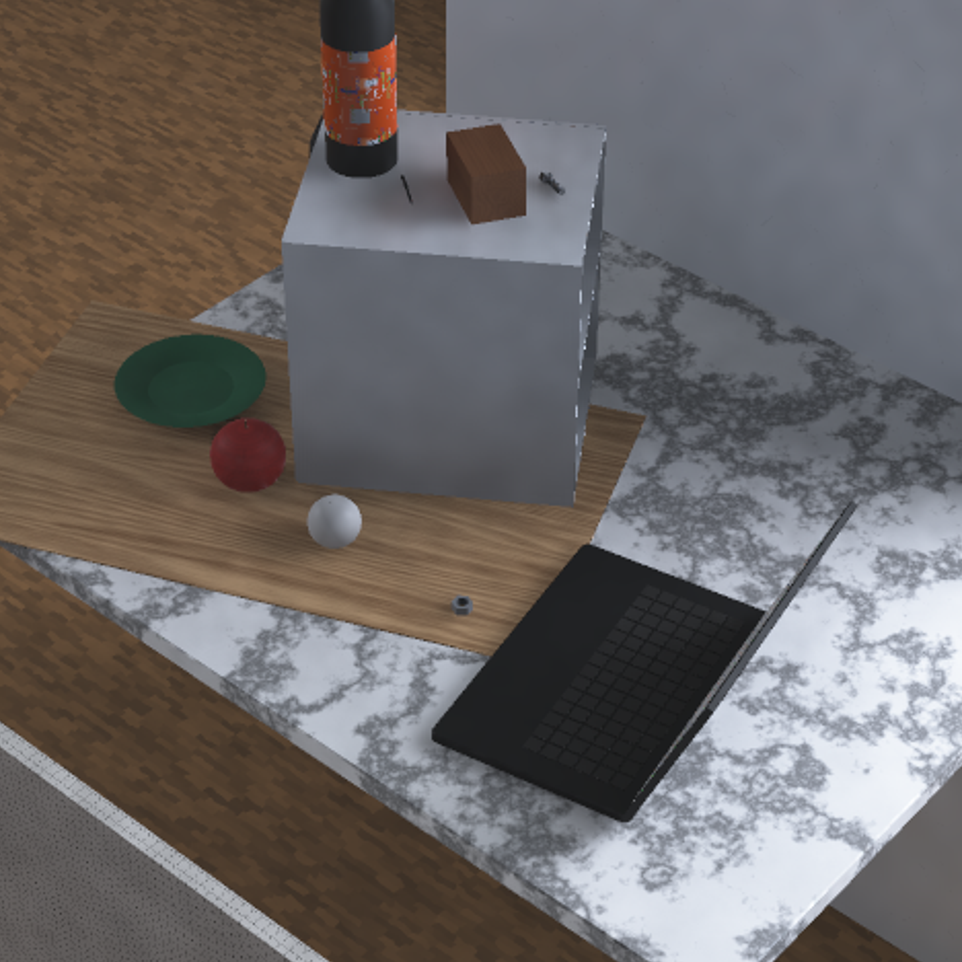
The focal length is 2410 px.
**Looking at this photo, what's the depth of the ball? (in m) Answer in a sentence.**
I'd say 2.5 m.

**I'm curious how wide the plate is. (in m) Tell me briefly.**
Maybe 0.17 m.

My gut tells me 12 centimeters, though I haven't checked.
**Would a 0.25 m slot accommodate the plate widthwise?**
Yes

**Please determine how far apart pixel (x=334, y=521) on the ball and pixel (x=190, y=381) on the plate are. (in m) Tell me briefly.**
Somewhere around 0.34 m.

